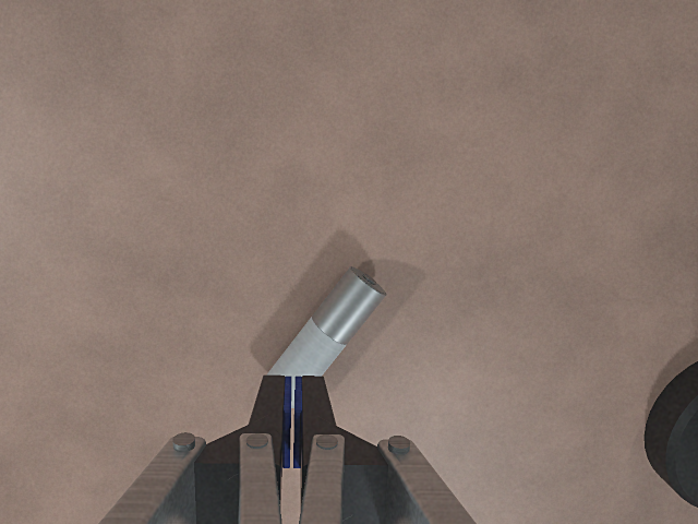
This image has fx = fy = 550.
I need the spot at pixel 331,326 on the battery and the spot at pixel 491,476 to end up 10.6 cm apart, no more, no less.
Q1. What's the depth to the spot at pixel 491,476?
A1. 30.6 cm

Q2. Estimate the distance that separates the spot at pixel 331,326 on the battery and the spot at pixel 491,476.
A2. 13.7 cm

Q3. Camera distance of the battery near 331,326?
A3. 24.5 cm

